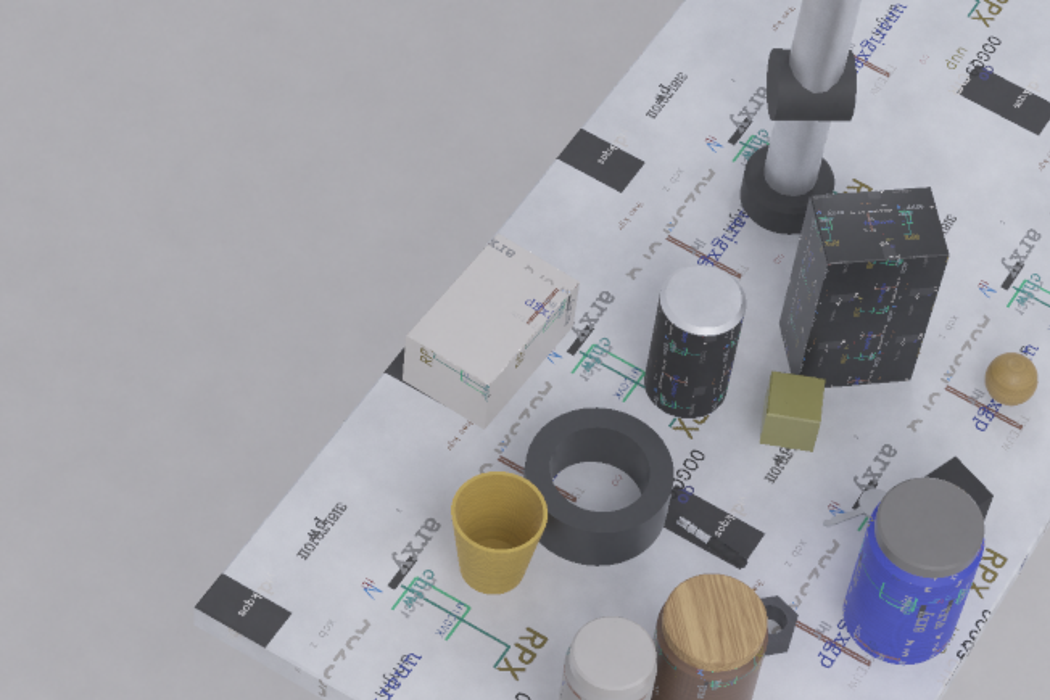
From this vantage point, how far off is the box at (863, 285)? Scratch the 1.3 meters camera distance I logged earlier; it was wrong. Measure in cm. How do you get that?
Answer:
Real size: about 11.4 cm
Edge pixels: (792, 266), (935, 301)
Size in pixels = sqrt((935 - 792)^2 + (301 - 266)^2) = 147 px
Focal length: about 3180 px
Depth = focal length * real size / size in pixels = 3180 * 11.4 / 147 = 246.6 cm
